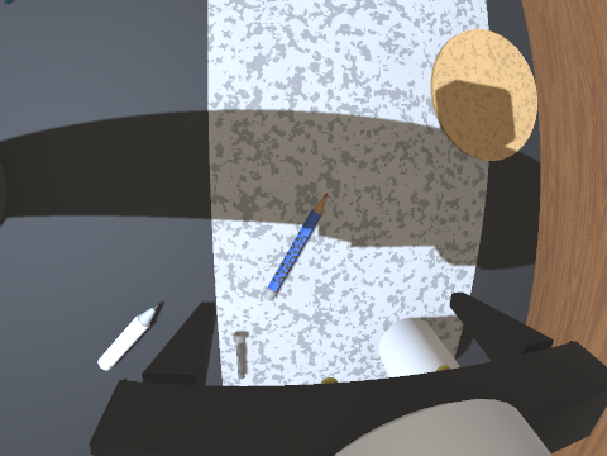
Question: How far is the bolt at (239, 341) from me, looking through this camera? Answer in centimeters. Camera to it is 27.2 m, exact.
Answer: 27.2 m can't be right. It looks like about 27.2 centimetres.

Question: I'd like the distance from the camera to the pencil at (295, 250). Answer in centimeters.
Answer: 25.7 centimetres

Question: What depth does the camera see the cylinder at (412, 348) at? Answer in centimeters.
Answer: 25.2 centimetres

